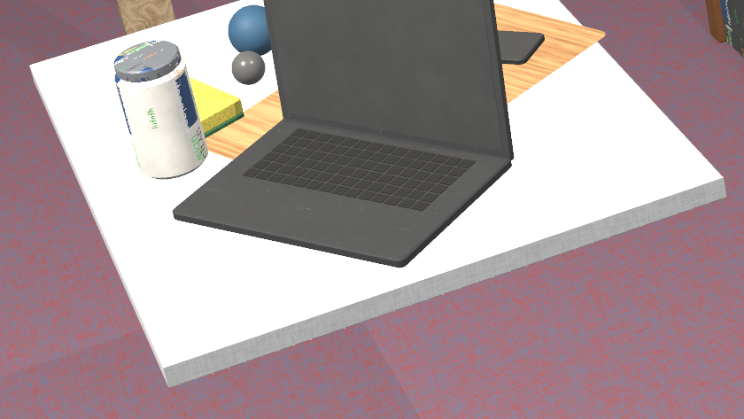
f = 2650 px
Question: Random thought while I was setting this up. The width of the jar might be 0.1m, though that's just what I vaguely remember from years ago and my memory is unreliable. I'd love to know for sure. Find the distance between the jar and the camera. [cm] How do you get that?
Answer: Real span ≈ 8.4 cm
Edges: (125, 119), (195, 100)
Span in pixels = sqrt((195 - 125)^2 + (119 - 100)^2) = 73 px
Depth = focal length * real span / span in pixels = 2650 * 8.4 / 73 = 304.9 cm
